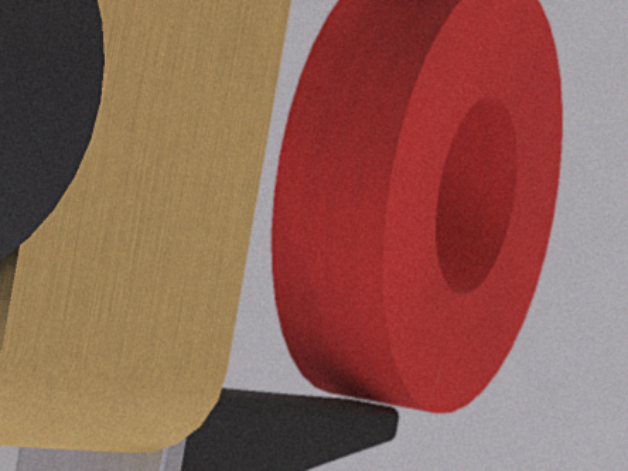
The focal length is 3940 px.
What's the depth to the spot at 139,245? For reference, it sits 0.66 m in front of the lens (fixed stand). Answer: 0.66 m
